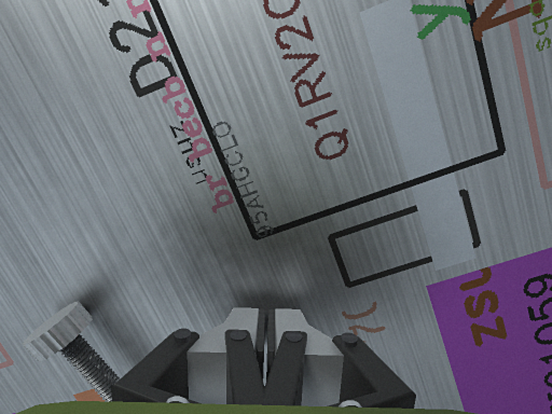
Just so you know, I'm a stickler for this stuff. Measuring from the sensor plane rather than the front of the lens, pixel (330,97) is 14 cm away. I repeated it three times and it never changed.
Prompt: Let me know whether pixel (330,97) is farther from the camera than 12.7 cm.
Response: Yes

